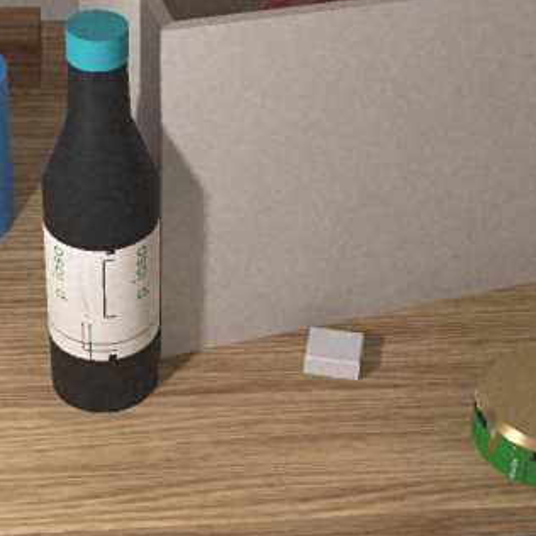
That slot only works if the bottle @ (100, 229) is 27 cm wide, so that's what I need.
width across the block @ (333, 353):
3 cm
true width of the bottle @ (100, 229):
5.8 cm
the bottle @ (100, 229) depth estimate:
75.2 cm
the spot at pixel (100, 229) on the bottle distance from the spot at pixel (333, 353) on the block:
17.5 cm
